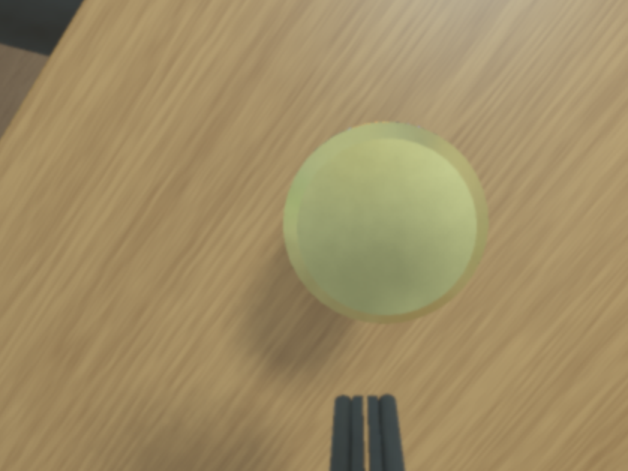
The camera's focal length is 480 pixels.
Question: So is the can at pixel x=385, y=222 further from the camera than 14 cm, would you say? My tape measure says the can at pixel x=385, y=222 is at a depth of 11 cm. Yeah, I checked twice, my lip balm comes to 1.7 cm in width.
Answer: No

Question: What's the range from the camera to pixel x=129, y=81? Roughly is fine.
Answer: 23 cm from the camera.

